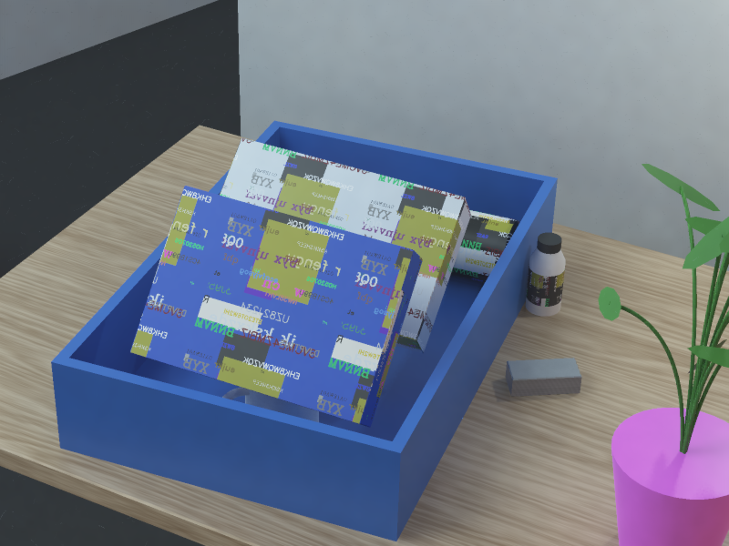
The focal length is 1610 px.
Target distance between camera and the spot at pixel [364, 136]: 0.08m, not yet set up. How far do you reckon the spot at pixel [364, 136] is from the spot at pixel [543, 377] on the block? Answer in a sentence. Between the spot at pixel [543, 377] on the block and the spot at pixel [364, 136], the distance is 0.71m.
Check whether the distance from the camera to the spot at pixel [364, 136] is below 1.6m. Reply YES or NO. NO.
